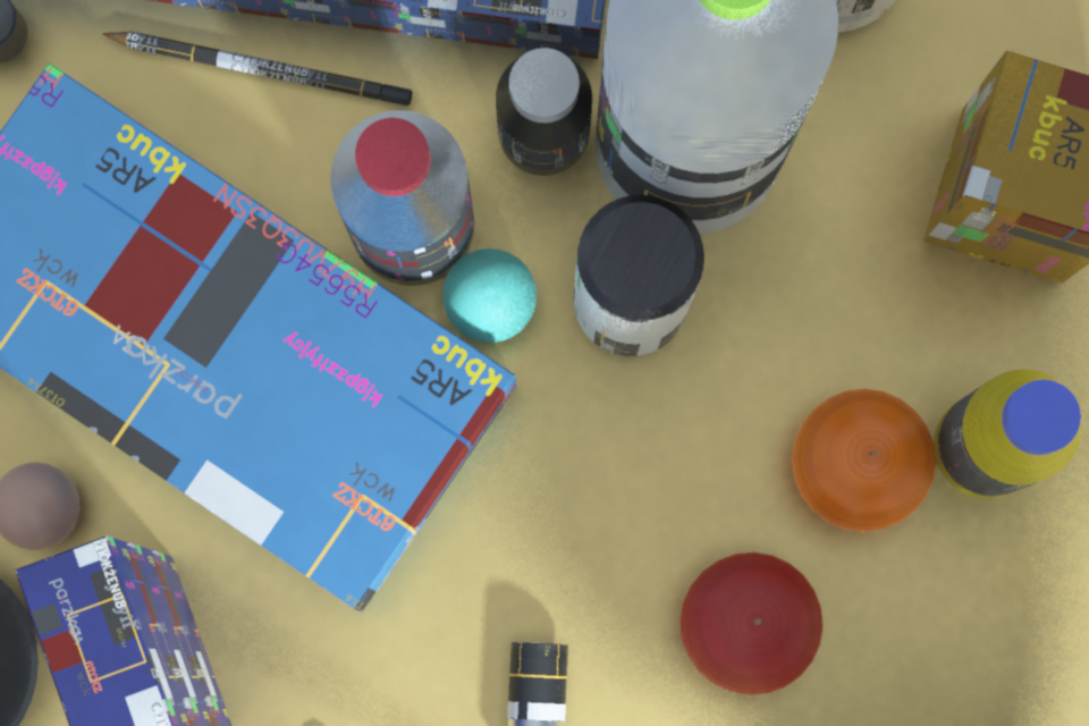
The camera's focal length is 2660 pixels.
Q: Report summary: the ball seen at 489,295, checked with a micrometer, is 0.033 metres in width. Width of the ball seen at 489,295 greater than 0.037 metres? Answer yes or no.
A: No.
